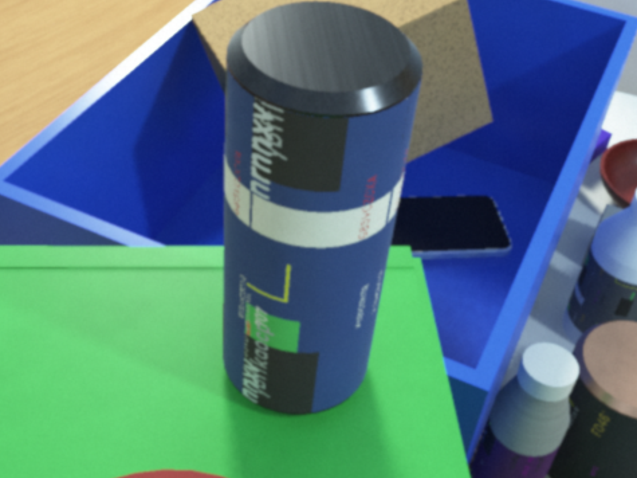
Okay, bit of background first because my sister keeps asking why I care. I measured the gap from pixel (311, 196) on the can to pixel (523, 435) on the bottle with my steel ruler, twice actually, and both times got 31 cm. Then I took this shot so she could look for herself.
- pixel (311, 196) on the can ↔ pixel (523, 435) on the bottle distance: 31 cm
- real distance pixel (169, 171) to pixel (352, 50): 48.6 cm
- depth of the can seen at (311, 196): 24.7 cm
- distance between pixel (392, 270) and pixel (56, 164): 27.3 cm
